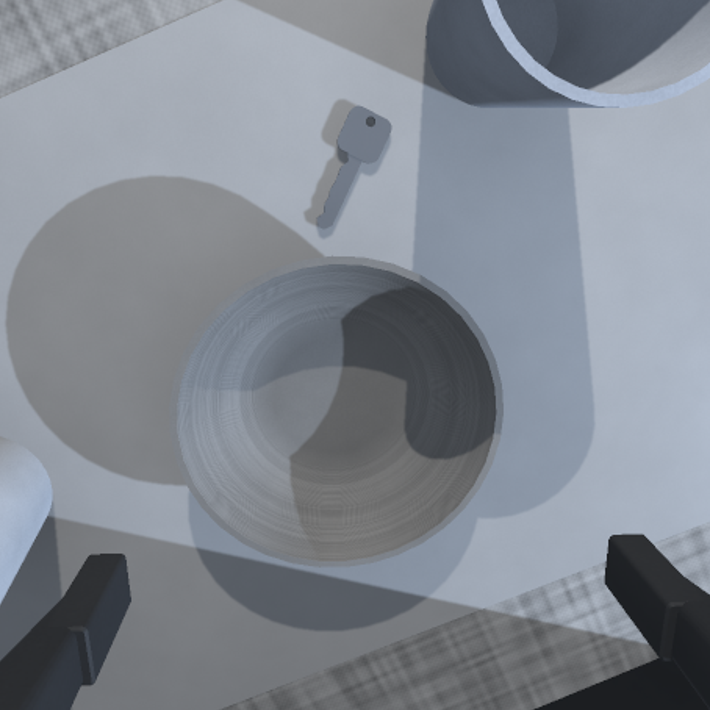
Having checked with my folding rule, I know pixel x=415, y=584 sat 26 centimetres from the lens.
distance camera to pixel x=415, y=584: 26 centimetres.
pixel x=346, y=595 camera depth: 26 centimetres.
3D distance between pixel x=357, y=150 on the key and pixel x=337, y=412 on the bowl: 10 centimetres.
